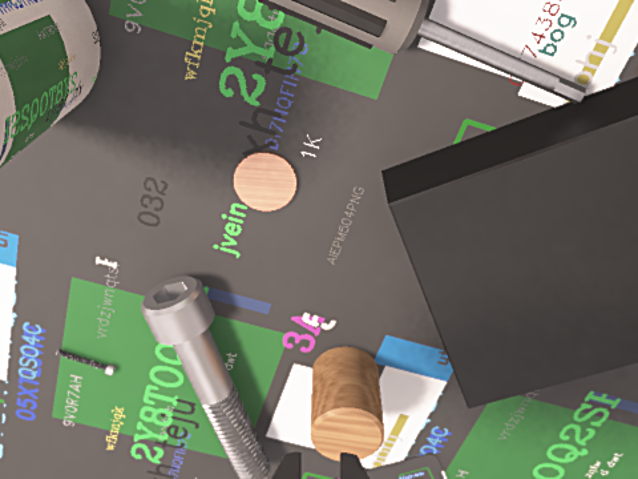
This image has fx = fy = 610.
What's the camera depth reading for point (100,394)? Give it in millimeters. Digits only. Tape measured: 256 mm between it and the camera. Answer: 256
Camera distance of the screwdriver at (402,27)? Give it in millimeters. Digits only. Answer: 163
